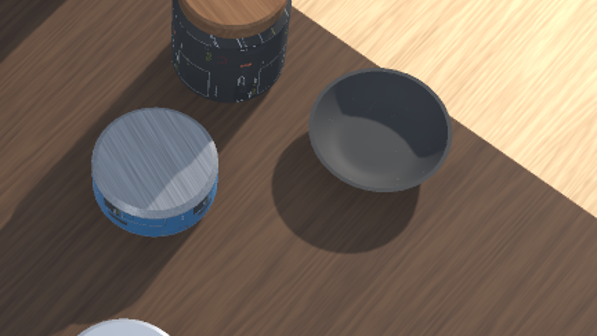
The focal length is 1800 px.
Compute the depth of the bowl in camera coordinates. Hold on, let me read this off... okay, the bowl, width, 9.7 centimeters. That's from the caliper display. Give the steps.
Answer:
Real size ≈ 9.7 cm (your figure)
Edges: (308, 129), (451, 129)
Size in pixels = 451 - 308 = 143 px
Distance from the camera = focal length × real size / size in pixels = 1800 × 9.7 / 143 = 122.1 cm
